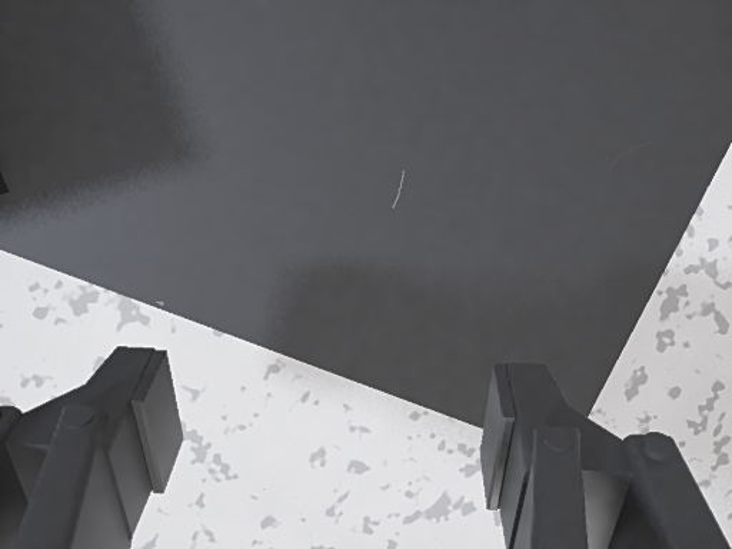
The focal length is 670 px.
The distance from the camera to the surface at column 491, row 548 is 19.8 centimetres.
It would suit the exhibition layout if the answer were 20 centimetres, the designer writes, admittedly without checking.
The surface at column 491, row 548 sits 19.8 centimetres from the camera.
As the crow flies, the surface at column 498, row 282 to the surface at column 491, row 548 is 8.1 centimetres.
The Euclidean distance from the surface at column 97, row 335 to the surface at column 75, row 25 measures 7.5 centimetres.
